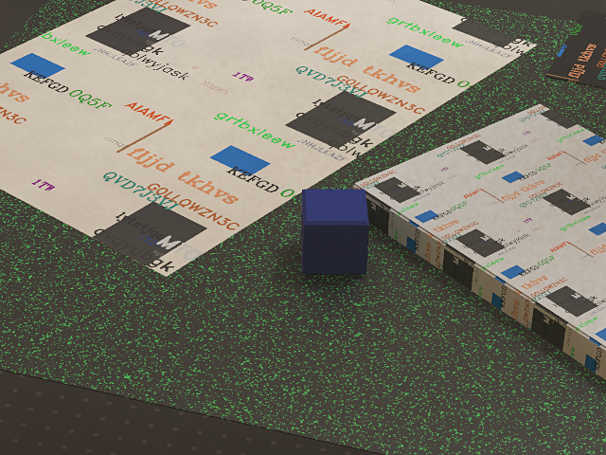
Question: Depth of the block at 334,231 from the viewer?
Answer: 78.2 cm

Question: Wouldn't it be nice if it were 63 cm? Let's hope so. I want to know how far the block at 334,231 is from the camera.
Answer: 78.2 cm

